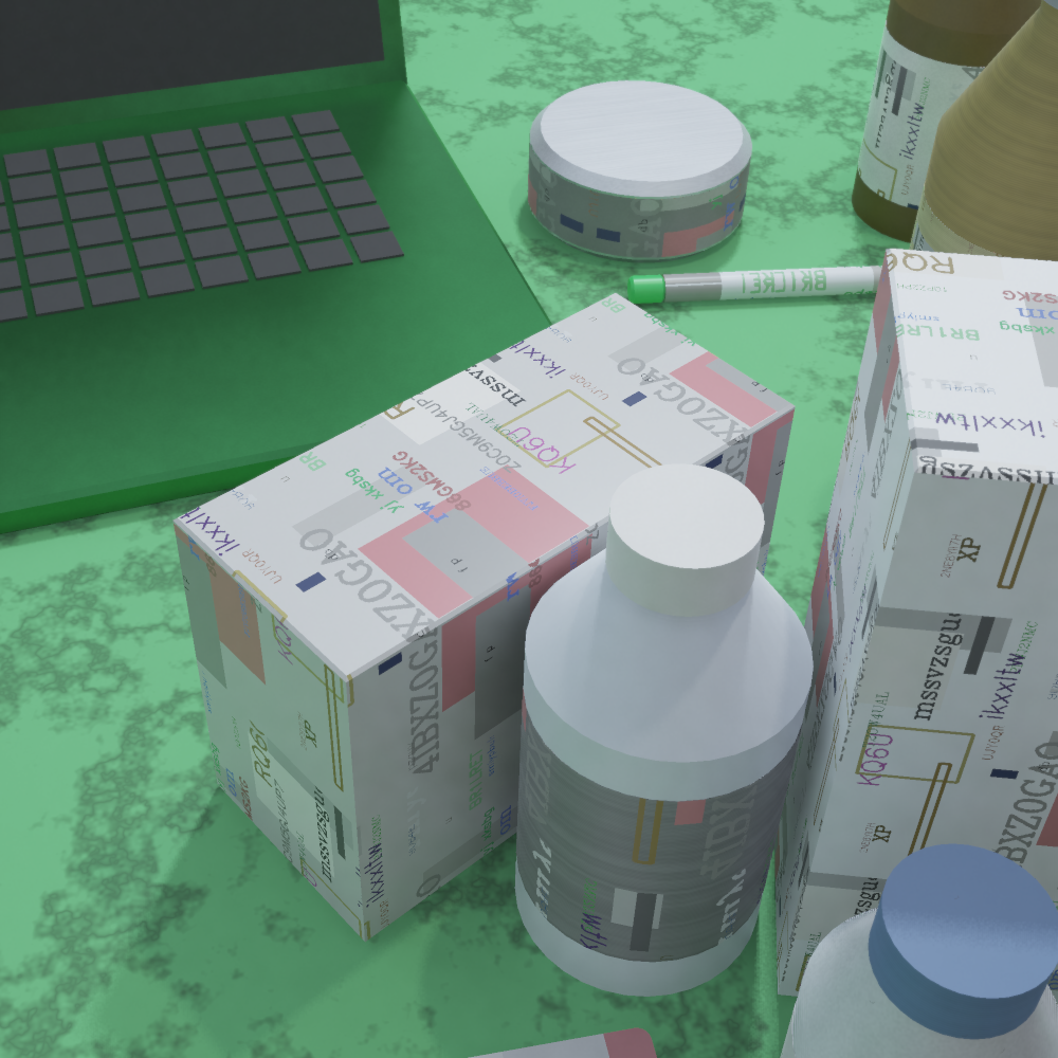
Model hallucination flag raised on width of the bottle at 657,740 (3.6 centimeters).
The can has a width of 8.2 centimeters.
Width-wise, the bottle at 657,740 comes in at 5.8 centimeters.
